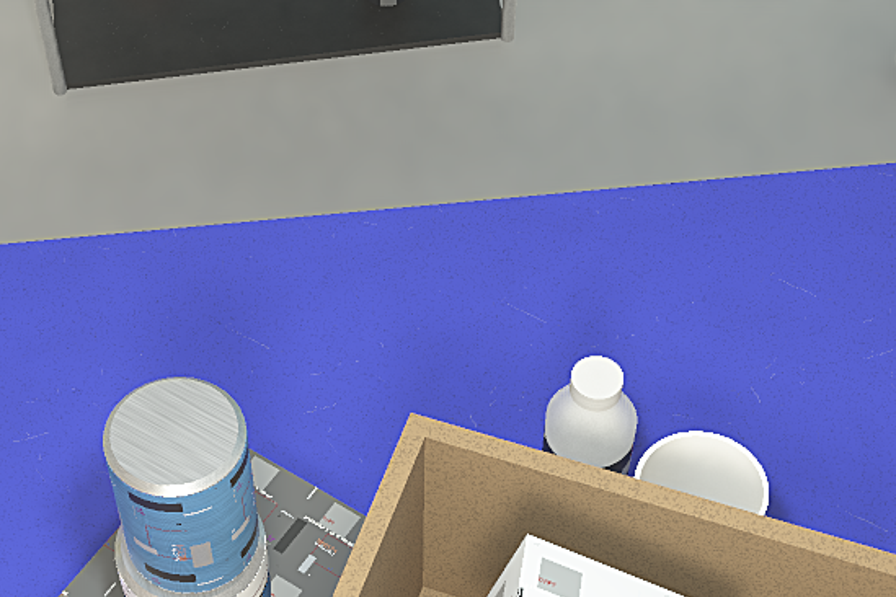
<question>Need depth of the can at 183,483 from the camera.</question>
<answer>Roughly 95.4 centimetres</answer>
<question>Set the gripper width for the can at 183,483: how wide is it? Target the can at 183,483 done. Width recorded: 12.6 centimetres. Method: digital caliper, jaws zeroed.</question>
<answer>12.6 centimetres</answer>
